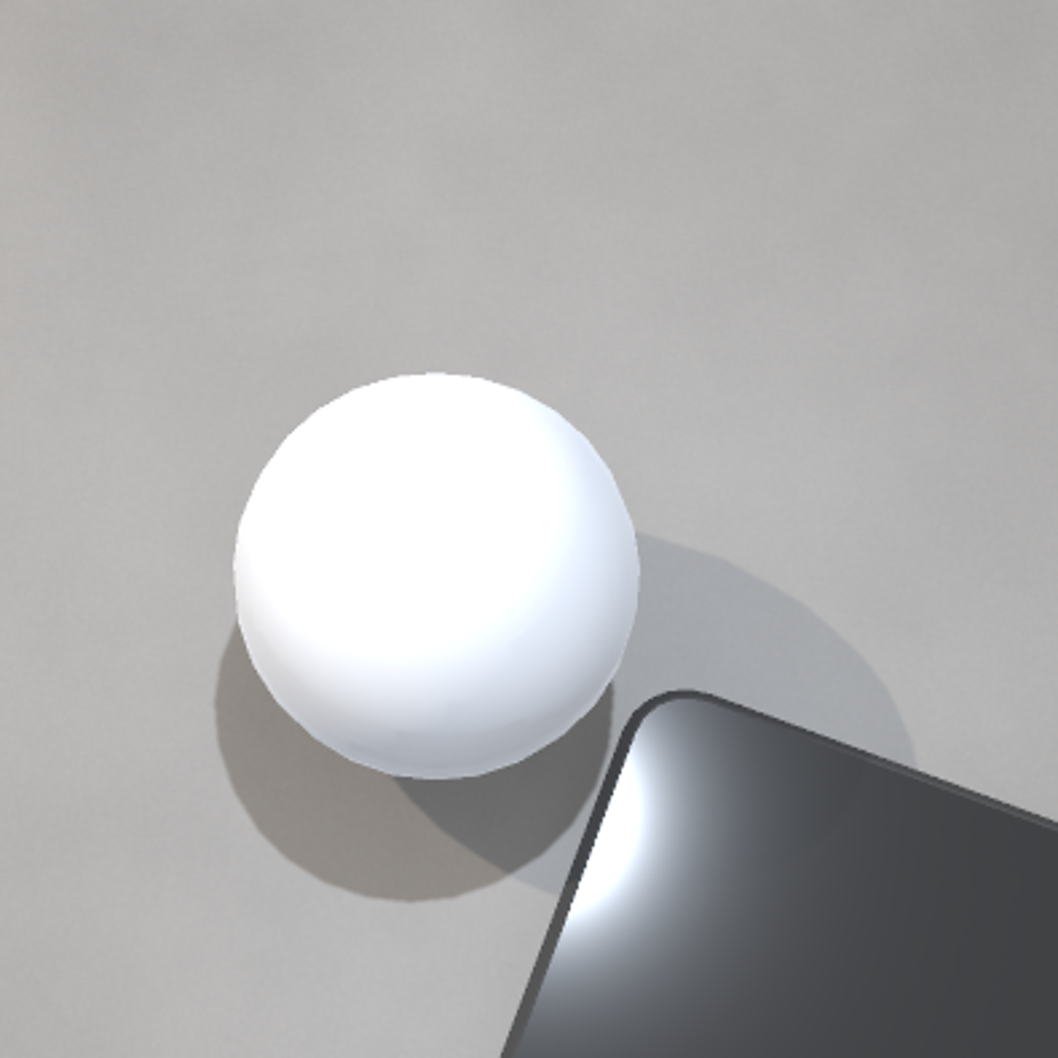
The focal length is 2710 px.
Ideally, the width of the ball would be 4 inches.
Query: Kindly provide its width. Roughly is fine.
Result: Maybe 2 inches.
